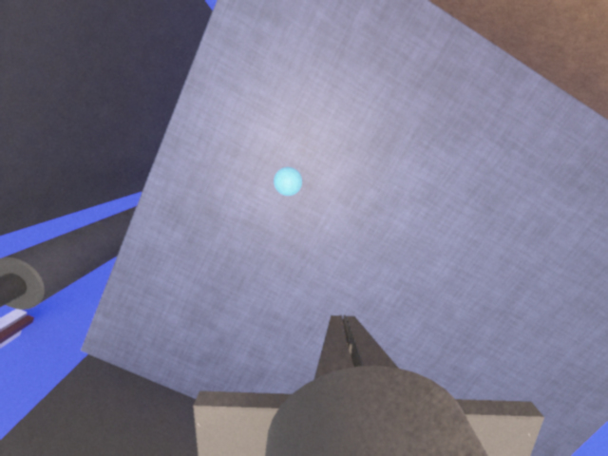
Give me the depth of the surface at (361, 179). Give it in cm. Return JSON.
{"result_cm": 43.9}
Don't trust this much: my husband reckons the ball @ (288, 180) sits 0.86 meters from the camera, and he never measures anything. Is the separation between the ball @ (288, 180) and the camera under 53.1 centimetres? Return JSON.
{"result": true}
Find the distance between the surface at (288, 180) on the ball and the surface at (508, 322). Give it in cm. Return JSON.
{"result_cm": 43.5}
